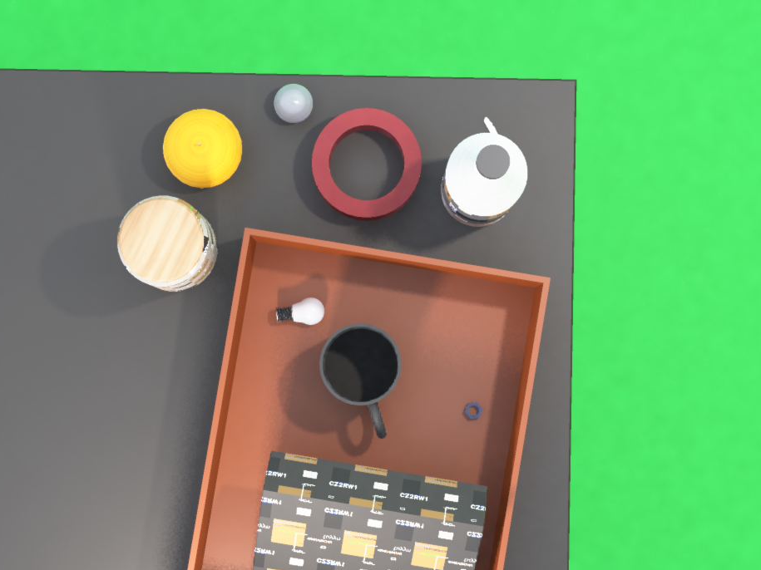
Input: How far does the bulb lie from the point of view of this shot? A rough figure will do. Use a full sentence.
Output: Measured from the camera, the bulb is 2.2 metres away.
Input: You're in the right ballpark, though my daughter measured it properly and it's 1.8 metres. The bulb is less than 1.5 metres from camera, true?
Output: No
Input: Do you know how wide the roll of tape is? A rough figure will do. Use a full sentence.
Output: For the roll of tape, the width is 0.1 metres.
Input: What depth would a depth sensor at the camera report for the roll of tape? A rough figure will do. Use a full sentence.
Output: The range from the camera to the roll of tape is 1.8 metres.
